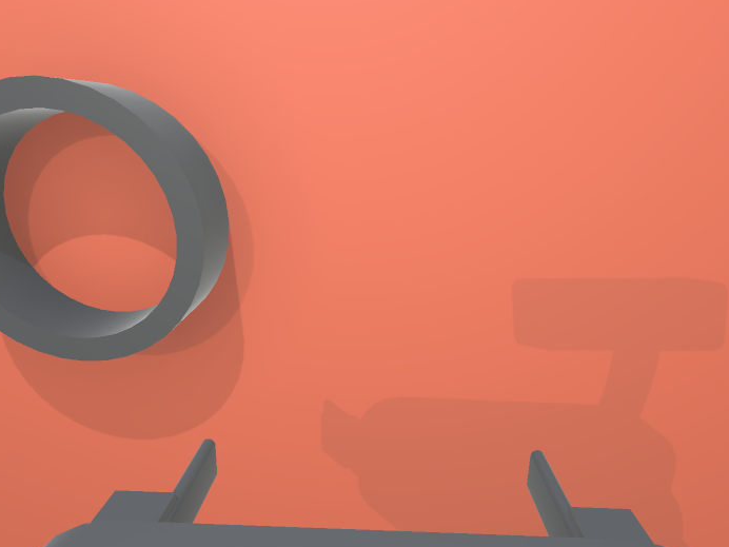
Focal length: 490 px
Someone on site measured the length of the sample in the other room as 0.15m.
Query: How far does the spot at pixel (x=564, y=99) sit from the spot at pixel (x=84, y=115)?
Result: Roughly 0.15m.
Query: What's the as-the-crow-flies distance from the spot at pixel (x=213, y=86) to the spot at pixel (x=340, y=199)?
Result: Roughly 0.06m.
